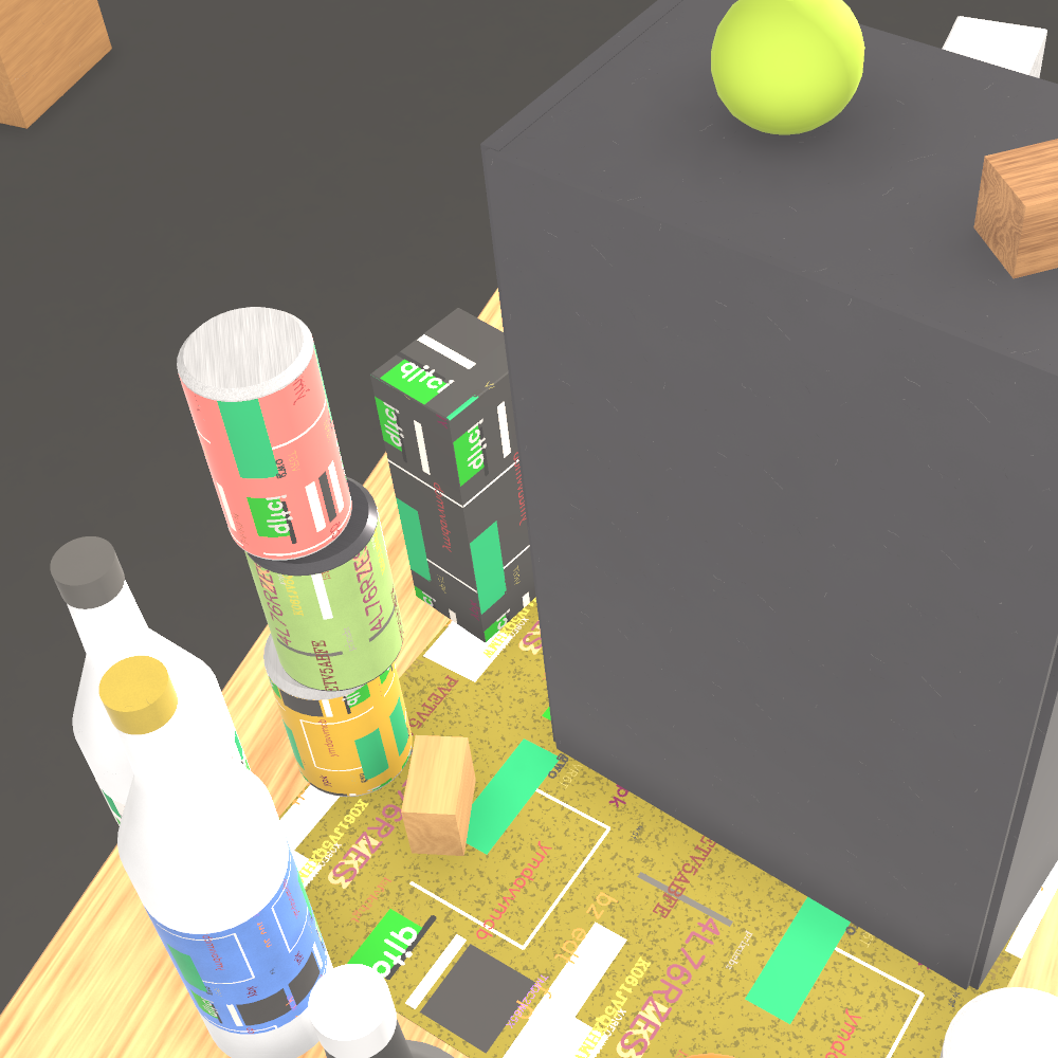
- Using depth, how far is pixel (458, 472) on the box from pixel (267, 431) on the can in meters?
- 0.203 m.
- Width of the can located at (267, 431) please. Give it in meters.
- 0.064 m.
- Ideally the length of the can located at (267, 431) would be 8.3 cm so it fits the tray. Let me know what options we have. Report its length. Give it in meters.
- 0.132 m.
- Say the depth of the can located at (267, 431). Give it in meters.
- 0.774 m.
